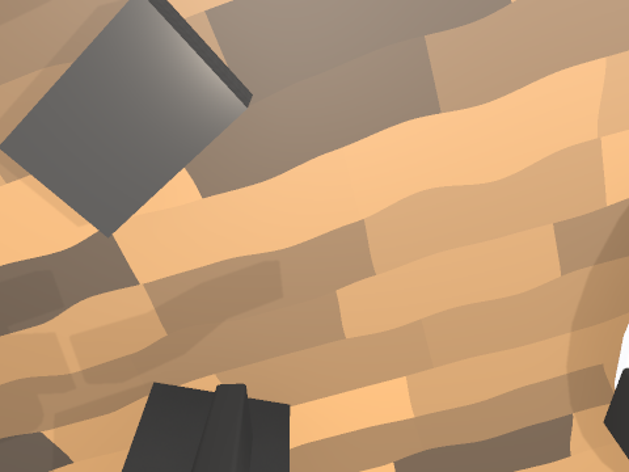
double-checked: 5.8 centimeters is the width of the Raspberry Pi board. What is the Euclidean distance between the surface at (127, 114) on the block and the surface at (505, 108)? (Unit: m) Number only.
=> 0.113
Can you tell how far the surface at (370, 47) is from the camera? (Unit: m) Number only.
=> 0.143
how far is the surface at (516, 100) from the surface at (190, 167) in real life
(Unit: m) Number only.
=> 0.106
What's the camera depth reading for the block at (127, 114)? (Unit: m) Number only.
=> 0.13
